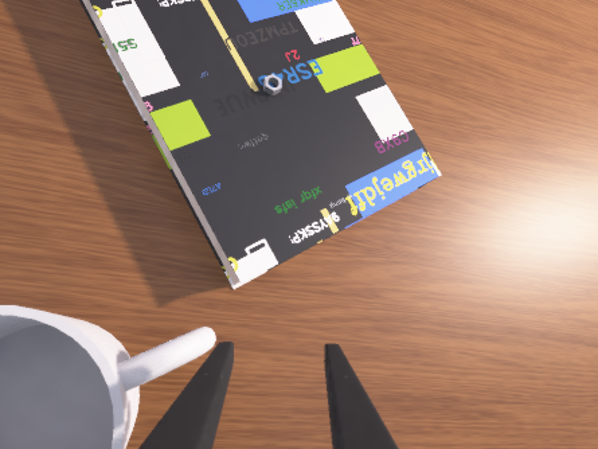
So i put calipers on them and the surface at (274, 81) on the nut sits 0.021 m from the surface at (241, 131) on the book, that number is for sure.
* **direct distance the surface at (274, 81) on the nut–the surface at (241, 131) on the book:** 0.021 m
